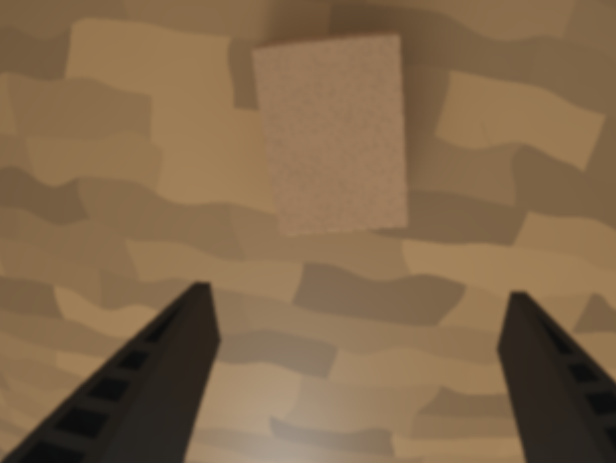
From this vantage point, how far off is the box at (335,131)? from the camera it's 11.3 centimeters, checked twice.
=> 11.3 centimeters
